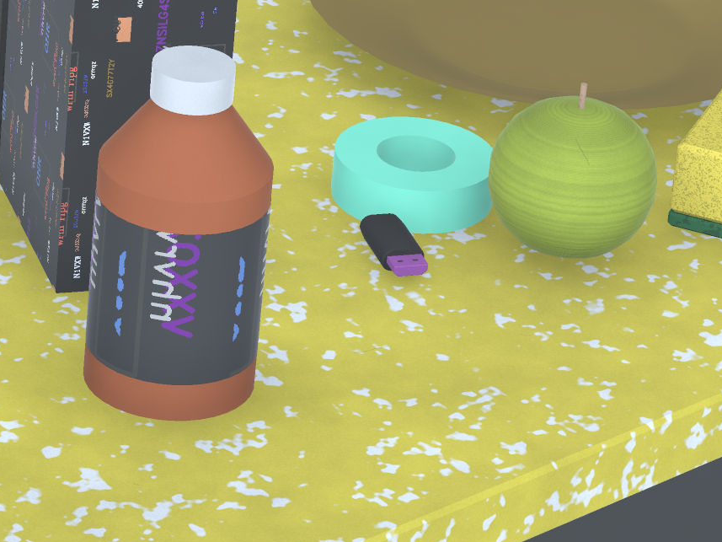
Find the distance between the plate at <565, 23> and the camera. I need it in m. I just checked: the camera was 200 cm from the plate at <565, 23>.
2 m

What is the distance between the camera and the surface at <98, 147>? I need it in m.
1.72 m

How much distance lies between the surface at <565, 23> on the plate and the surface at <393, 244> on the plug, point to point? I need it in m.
0.24 m

